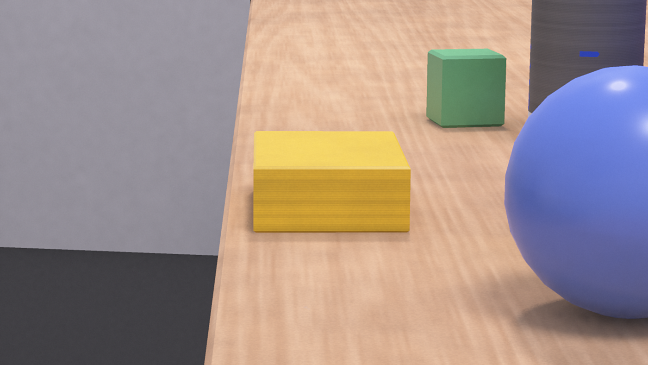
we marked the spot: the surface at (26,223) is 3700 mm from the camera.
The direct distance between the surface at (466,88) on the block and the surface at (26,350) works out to 2364 mm.
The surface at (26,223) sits 3700 mm from the camera.
